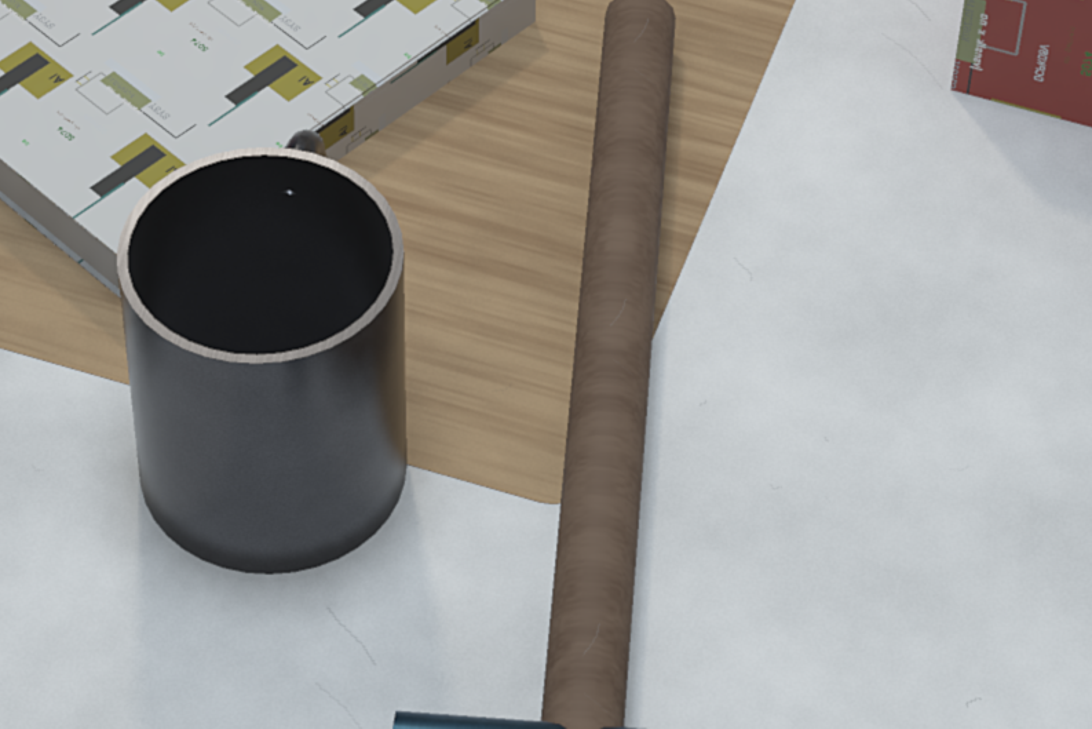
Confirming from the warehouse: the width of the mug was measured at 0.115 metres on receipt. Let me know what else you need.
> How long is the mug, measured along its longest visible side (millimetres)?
185 mm end to end.
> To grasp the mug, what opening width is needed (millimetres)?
That's given as 115 mm.
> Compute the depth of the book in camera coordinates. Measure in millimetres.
Depth: 1721 mm.
